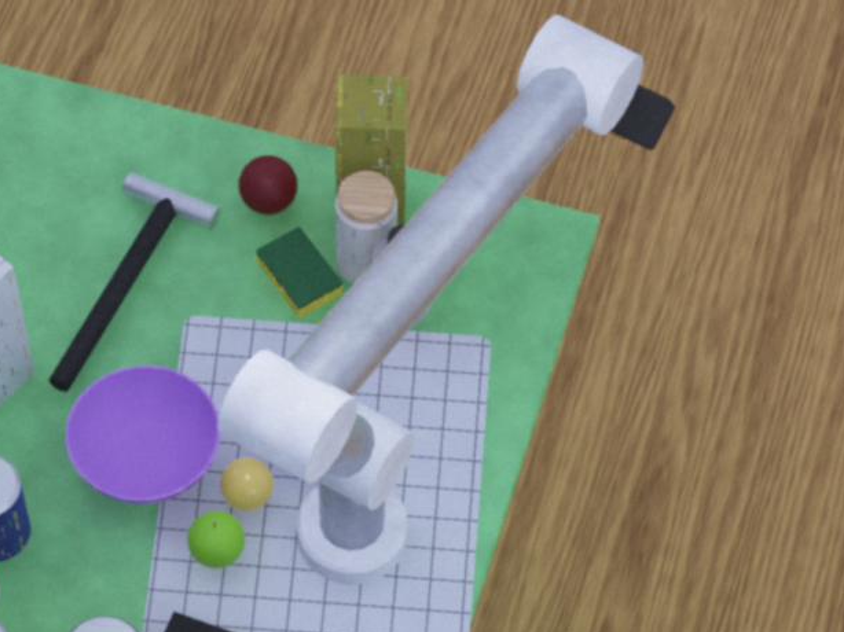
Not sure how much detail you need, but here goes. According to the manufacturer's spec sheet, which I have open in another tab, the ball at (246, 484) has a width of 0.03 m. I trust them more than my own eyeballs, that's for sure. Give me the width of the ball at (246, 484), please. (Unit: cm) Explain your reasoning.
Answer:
Real span ≈ 3.0 cm (as stated)
No estimate is needed, so the answer is 3.0 cm.
